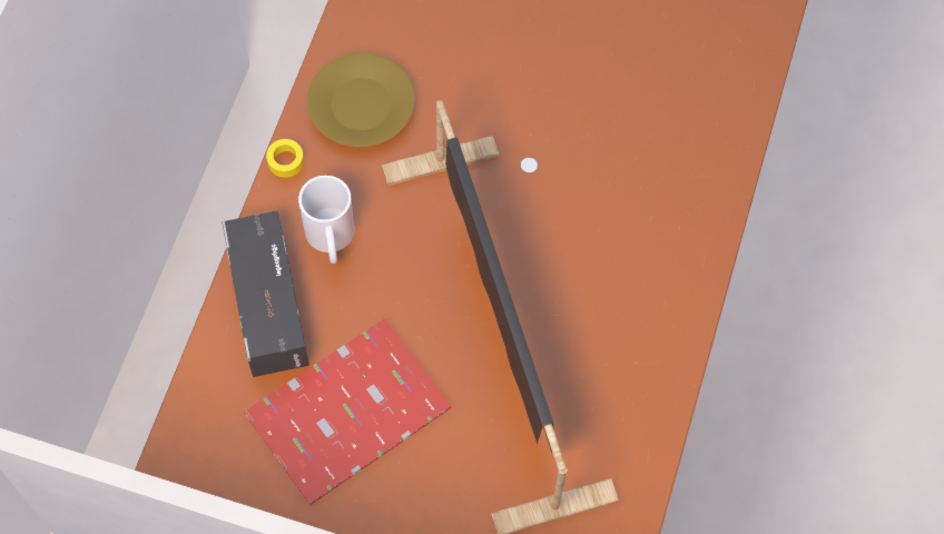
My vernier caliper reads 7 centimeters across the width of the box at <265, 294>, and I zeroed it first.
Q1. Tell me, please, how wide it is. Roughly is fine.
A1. 7 centimeters

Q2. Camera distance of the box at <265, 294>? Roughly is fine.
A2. 206 centimeters

